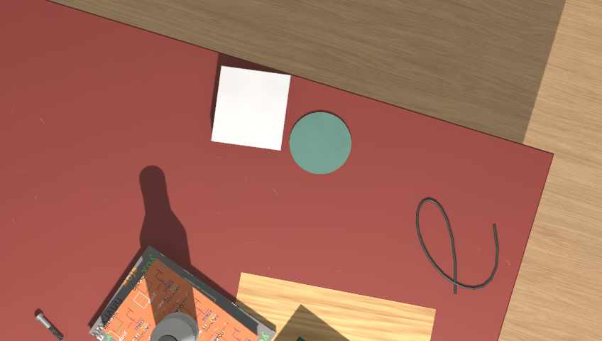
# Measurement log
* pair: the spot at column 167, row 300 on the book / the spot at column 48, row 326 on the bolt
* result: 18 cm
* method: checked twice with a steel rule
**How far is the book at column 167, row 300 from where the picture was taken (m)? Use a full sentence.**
Relative to the camera, the book at column 167, row 300 sits at a depth of 2.46 metres.

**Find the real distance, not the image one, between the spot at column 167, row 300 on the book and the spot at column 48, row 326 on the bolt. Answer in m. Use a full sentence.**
The spot at column 167, row 300 on the book and the spot at column 48, row 326 on the bolt are 0.18 metres apart.

